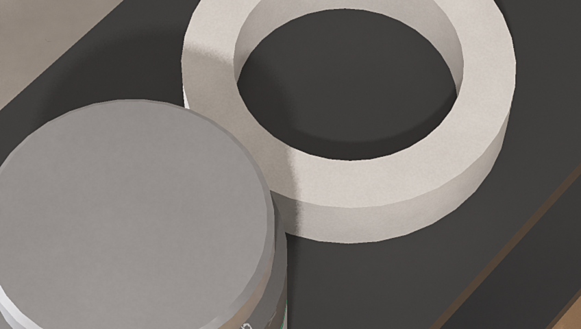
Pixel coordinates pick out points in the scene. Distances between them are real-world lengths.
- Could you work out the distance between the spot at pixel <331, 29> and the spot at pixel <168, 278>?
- 18 cm.
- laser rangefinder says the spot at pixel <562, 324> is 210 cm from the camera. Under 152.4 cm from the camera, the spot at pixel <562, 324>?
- No.
